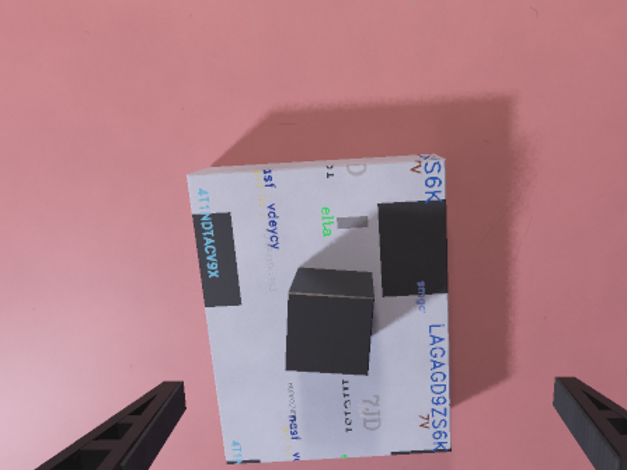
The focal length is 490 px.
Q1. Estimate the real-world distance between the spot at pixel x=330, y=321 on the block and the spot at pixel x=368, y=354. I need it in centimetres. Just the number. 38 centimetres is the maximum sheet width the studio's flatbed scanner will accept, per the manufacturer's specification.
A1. 2.3

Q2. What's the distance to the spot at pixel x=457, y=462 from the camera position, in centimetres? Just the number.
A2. 31.3

